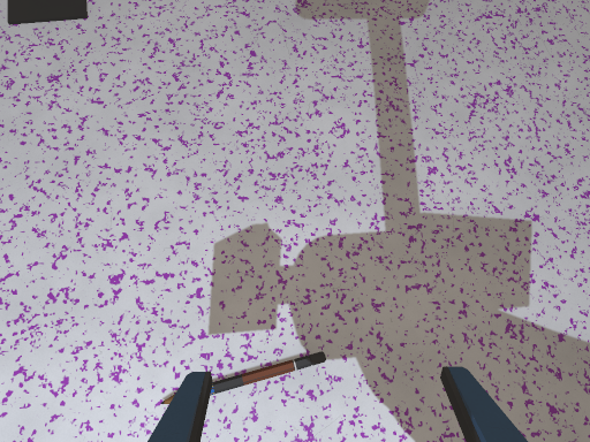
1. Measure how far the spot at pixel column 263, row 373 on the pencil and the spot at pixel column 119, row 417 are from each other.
roughly 9.2 centimetres
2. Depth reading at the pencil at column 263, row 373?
roughly 24.9 centimetres
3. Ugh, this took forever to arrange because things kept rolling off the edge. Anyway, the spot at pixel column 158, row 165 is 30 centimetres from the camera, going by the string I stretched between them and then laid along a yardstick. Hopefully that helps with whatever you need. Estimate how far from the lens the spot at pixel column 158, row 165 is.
30 centimetres
